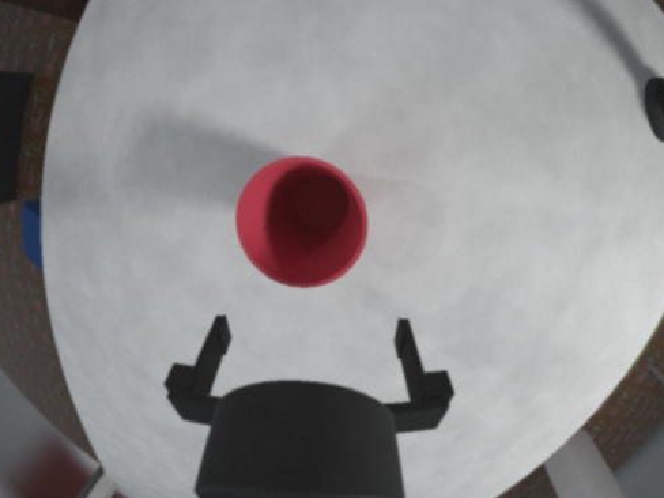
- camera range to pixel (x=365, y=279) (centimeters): 28
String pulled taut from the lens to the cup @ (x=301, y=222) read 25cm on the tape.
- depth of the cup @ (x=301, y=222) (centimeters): 25
